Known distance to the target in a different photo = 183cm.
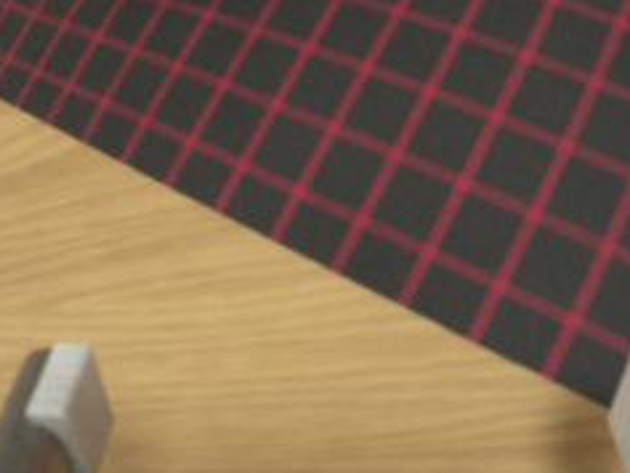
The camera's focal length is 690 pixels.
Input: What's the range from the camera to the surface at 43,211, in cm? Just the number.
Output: 21.2
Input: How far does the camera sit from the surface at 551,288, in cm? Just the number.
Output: 15.4
